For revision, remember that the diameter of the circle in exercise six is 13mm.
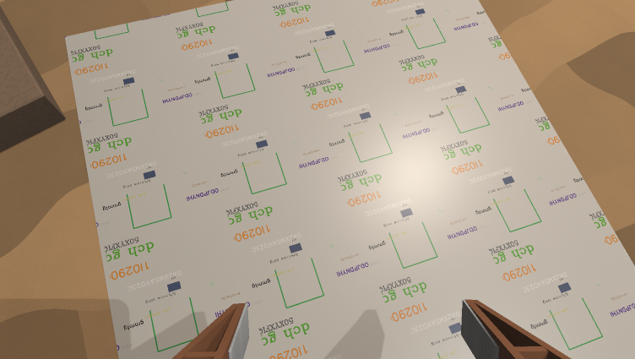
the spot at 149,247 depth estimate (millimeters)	181
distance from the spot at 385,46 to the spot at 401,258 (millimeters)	108
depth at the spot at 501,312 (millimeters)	178
